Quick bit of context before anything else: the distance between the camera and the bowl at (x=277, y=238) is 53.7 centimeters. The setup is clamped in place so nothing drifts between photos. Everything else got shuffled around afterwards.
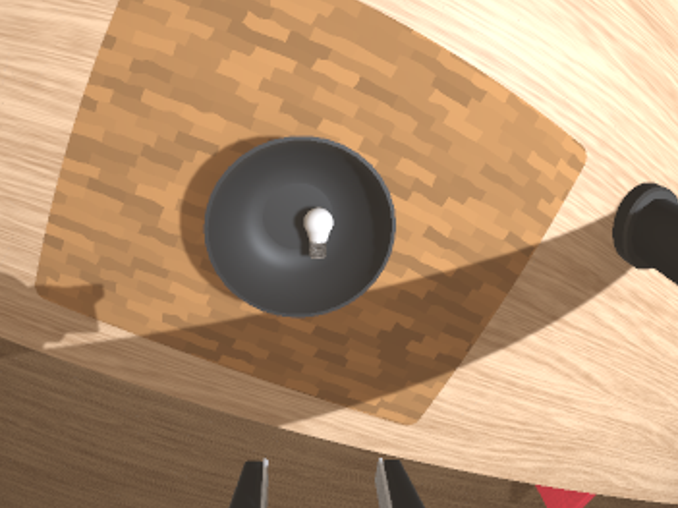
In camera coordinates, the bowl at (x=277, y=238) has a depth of 53.7 centimeters.
